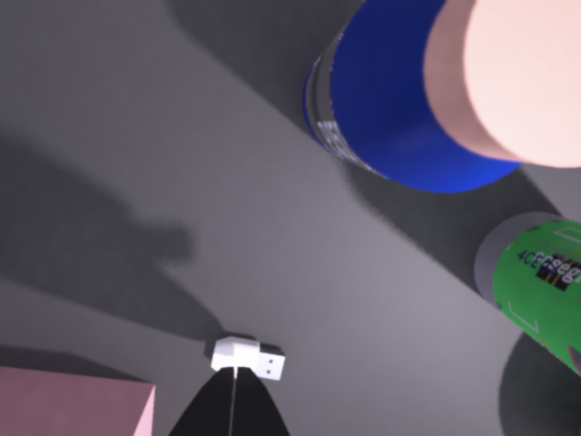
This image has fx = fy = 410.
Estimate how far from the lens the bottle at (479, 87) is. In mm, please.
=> ~54 millimeters.
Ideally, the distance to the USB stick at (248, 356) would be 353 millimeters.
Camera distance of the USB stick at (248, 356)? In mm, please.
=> ~177 millimeters.
